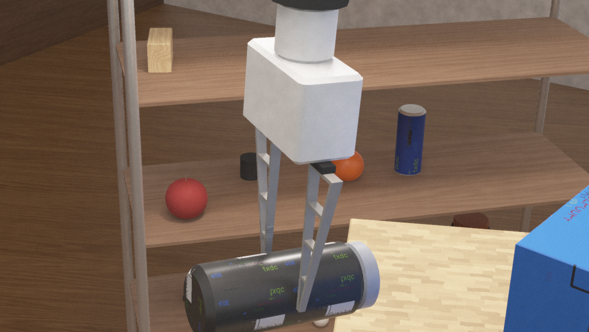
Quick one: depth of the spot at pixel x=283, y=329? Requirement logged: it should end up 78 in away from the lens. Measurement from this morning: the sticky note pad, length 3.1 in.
74.1 in
